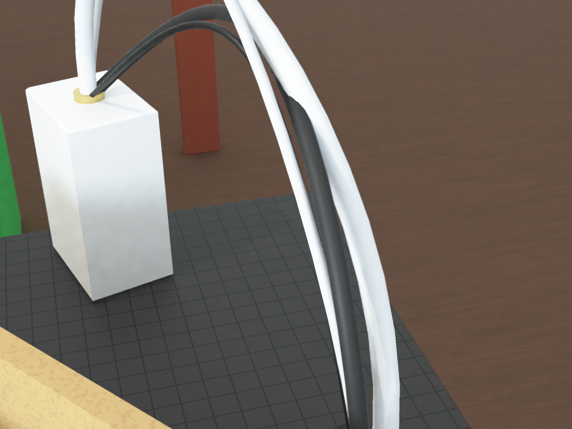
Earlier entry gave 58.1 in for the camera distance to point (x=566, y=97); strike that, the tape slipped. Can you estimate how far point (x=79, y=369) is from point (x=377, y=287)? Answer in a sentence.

Going straight from point (x=377, y=287) to point (x=79, y=369) covers 10 in.

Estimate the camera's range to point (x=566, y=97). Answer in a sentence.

Measured from the camera, point (x=566, y=97) is 114.9 in away.

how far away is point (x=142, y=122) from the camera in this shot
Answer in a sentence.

The depth of point (x=142, y=122) is 22.3 in.

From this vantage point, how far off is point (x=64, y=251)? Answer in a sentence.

The camera depth at point (x=64, y=251) is 25.2 in.

